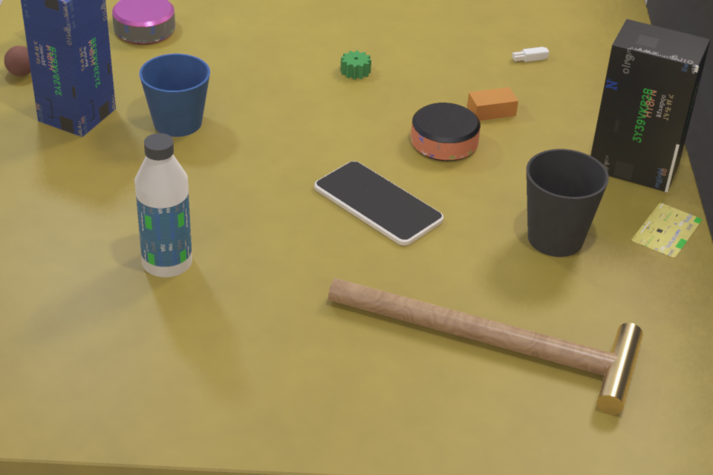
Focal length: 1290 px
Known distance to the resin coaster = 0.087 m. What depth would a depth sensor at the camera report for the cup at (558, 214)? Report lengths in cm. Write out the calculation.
True size ≈ 12.0 cm
Opposite edges: (567, 149), (567, 255)
Size in the image = 255 - 149 = 106 px
Depth = focal length * true size / size in the image = 1290 * 12.0 / 106 = 146.0 cm
